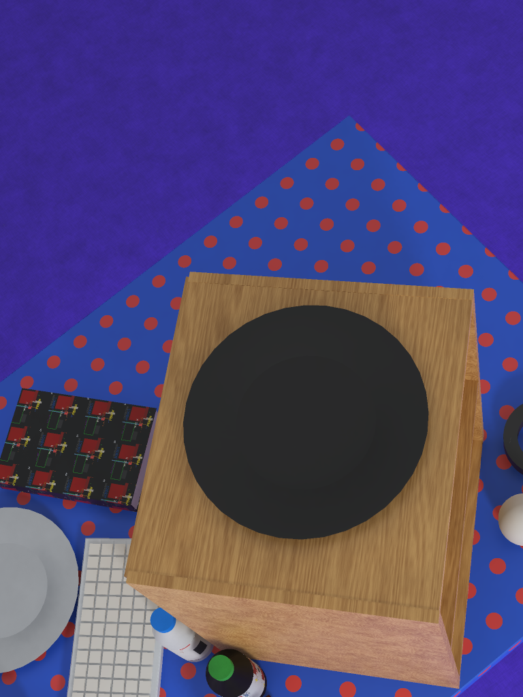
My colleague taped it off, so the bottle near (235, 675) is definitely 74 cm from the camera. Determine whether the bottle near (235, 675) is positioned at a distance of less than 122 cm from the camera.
Yes.

